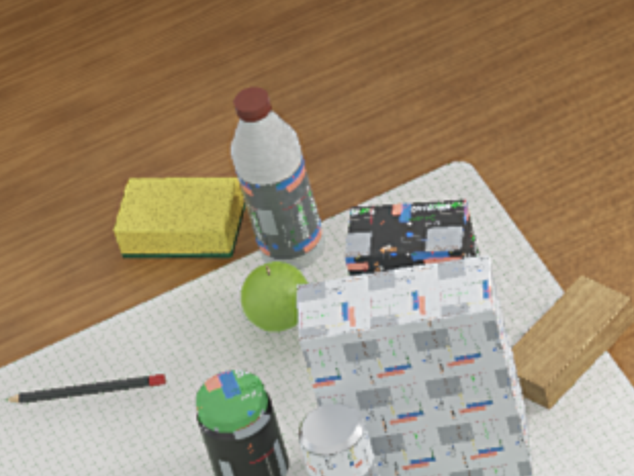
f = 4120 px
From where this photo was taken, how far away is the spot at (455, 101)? The camera sees the spot at (455, 101) at a depth of 3.68 m.
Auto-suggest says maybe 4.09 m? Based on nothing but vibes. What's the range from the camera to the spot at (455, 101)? The distance between the lens and the spot at (455, 101) is 3.68 m.
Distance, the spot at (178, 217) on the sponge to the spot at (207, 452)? Measured point to point, the spot at (178, 217) on the sponge and the spot at (207, 452) are 0.29 m apart.
